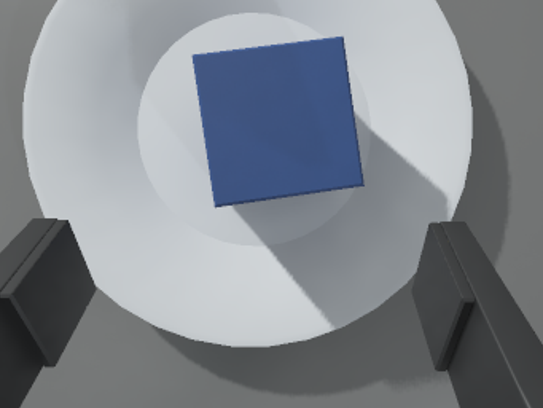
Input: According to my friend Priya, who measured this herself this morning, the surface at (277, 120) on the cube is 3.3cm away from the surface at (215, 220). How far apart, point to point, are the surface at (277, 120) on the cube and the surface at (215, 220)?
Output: 3.3cm.
